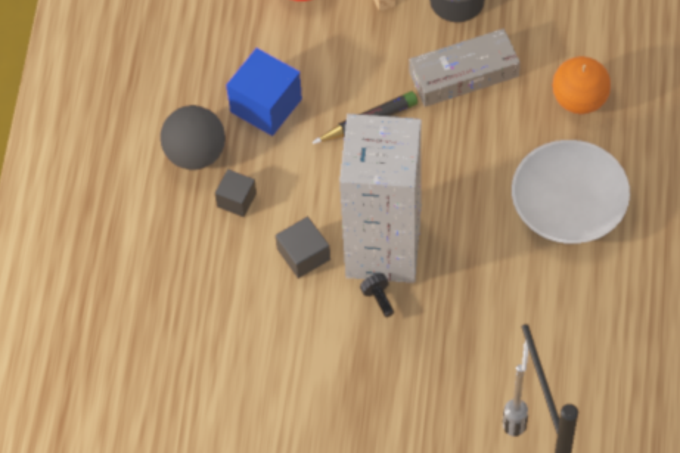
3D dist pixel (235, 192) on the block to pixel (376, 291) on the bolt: 18cm
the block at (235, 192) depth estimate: 220cm
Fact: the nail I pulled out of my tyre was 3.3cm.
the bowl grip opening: 12cm
